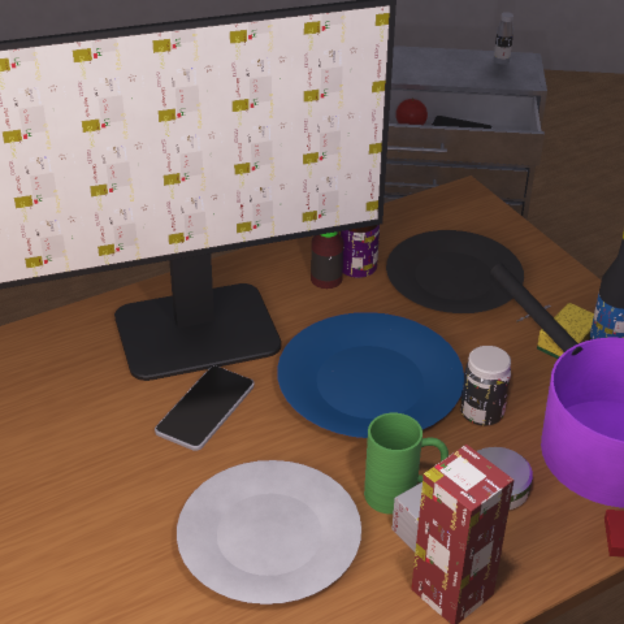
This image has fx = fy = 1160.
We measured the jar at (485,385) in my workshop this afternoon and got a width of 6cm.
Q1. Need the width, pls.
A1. 6cm

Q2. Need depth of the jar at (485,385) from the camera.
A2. 162cm

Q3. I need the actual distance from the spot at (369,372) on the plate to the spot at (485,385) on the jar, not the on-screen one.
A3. 21cm

